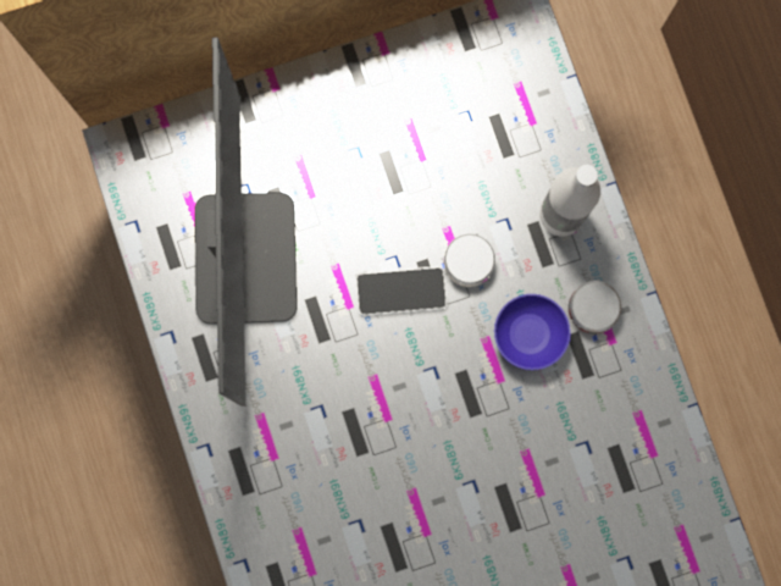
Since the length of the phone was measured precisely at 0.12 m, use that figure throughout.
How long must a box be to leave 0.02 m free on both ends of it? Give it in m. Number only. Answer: 0.16
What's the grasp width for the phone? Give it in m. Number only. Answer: 0.06
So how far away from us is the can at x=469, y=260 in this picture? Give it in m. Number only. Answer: 1.89
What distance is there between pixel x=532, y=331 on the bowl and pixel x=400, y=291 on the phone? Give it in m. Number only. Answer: 0.19
